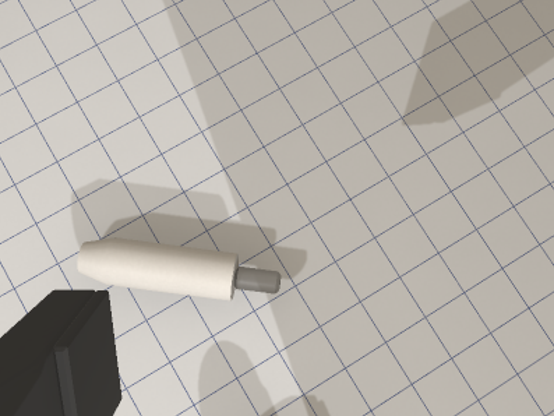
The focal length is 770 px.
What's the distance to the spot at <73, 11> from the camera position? 21.2 centimeters
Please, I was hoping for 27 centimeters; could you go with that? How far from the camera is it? 21.2 centimeters
